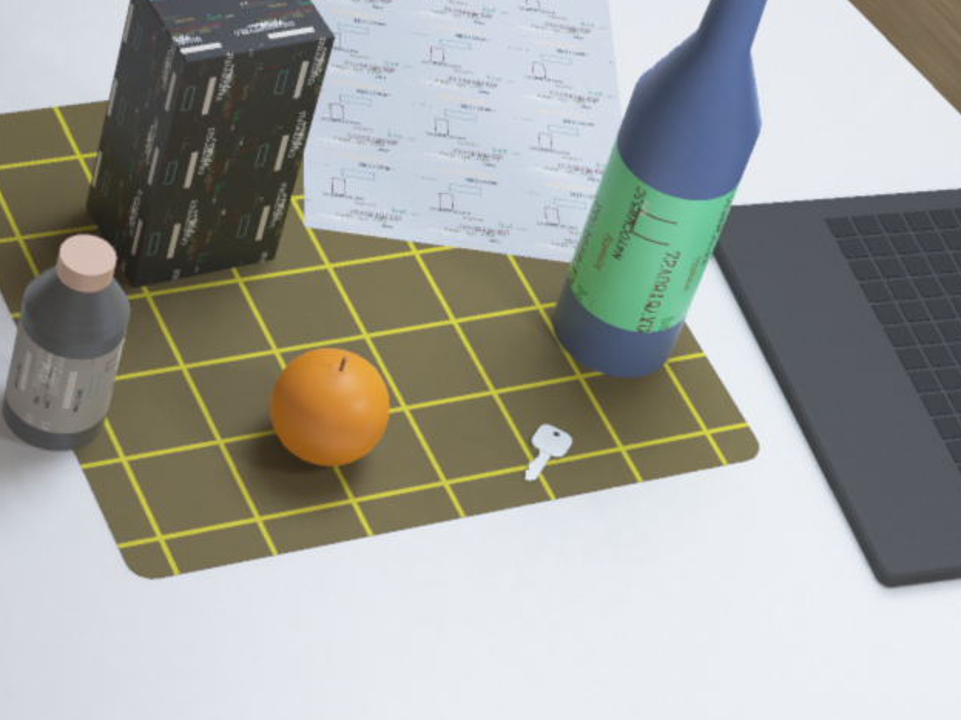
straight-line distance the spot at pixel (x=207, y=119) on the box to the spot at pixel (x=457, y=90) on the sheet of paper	0.3 m
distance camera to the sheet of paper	2.15 m
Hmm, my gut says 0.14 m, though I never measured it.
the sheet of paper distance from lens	2.15 m
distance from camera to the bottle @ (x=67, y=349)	1.8 m
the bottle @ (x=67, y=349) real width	0.05 m
